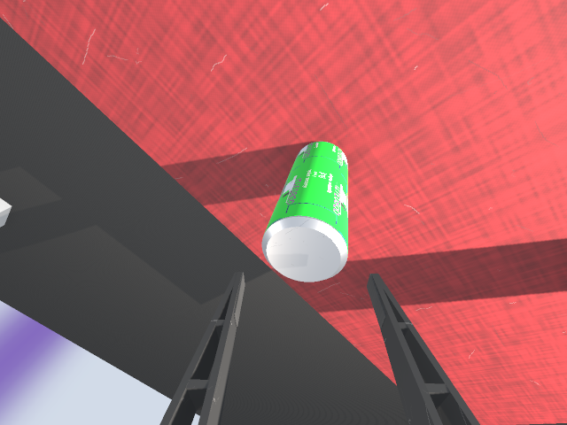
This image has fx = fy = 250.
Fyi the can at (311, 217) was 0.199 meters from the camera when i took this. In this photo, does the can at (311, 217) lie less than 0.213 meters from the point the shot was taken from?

Yes

